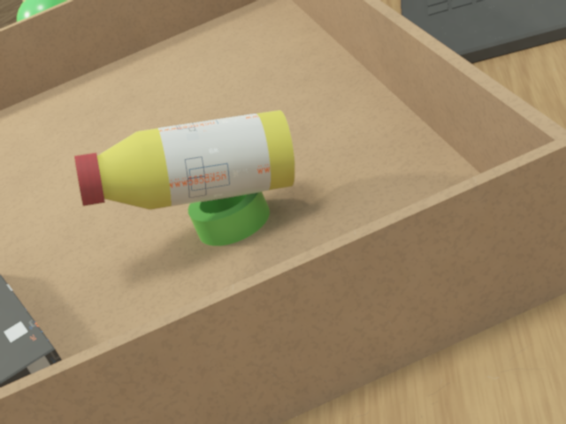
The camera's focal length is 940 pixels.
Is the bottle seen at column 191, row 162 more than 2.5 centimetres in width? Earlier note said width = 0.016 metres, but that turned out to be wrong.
Yes
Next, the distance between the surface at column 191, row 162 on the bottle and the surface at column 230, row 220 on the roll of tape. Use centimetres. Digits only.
4.8
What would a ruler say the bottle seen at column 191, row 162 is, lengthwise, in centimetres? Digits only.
12.4
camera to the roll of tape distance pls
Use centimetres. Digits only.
56.5
